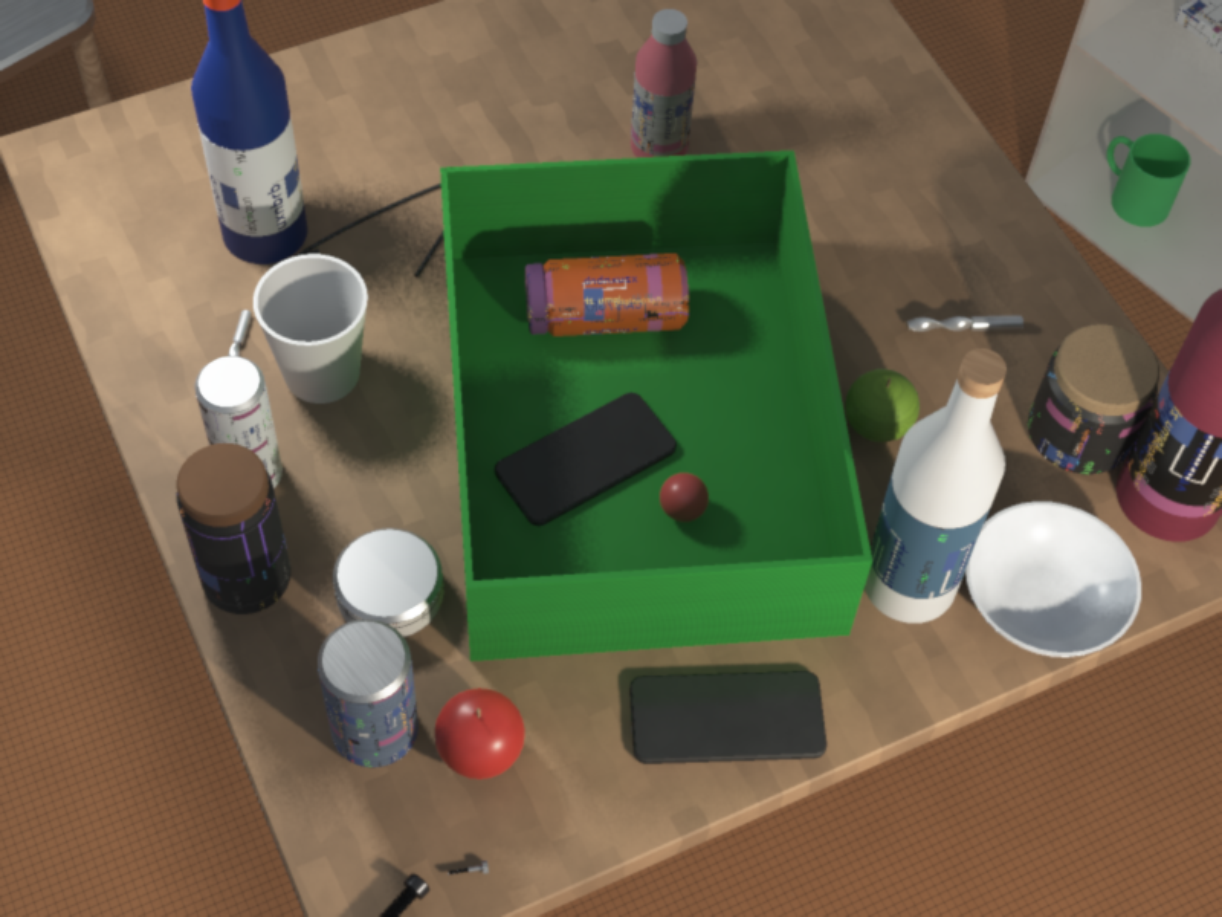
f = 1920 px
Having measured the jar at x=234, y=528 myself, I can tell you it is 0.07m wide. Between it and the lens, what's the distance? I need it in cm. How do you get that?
Physical size = 7.0 cm, as given
Endpoints: (187, 540), (278, 517)
Size in pixels = √((278 - 187)² + (540 - 517)²) = 94 px
Distance from the camera = focal length · physical size / size in pixels = 1920 · 7.0 / 94 = 143.0 cm
